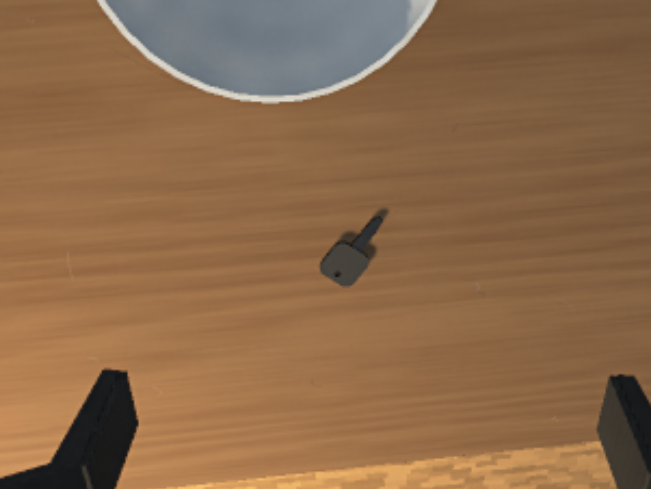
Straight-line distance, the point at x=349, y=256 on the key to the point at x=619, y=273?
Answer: 17.5 cm
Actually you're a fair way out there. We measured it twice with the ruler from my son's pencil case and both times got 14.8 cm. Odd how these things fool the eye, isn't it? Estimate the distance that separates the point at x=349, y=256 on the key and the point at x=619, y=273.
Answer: 14.8 cm
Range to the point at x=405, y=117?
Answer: 32.6 cm
